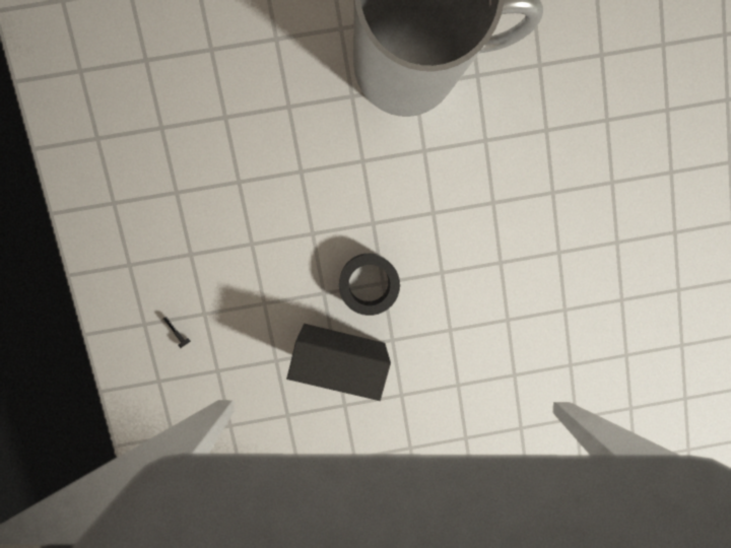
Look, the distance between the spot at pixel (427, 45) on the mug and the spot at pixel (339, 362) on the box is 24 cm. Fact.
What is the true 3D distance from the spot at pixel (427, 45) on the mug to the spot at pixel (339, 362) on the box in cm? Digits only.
24
